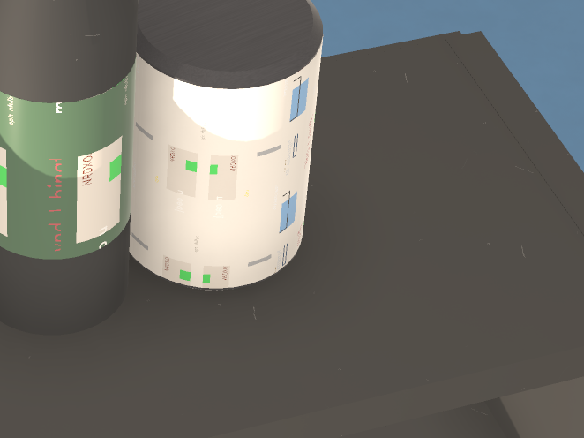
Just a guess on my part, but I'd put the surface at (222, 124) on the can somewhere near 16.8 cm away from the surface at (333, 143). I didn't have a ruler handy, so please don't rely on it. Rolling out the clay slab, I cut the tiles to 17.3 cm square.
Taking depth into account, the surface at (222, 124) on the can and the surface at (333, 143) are 14 cm apart.
